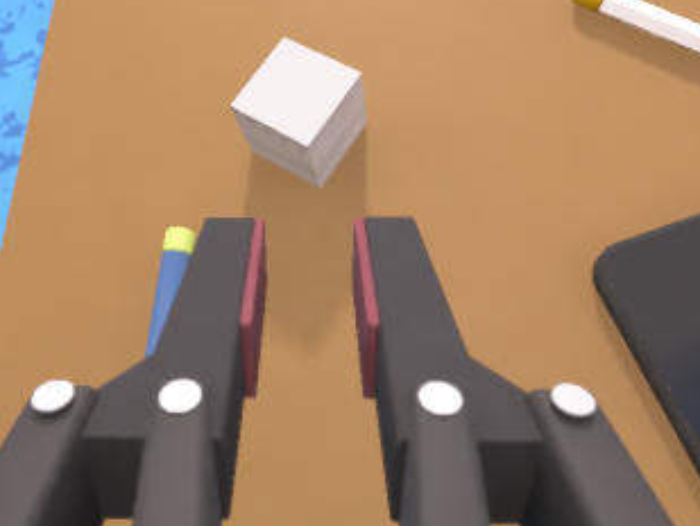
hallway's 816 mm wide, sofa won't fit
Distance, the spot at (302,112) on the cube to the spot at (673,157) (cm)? 12cm
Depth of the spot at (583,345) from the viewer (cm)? 19.1cm
